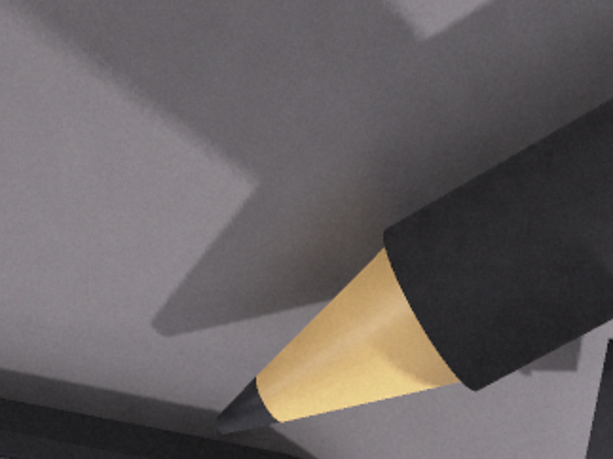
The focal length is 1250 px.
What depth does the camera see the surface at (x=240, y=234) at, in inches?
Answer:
5
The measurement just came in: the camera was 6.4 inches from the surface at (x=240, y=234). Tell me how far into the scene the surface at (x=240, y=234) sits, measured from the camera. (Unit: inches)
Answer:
6.4
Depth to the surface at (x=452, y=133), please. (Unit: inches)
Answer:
6.2
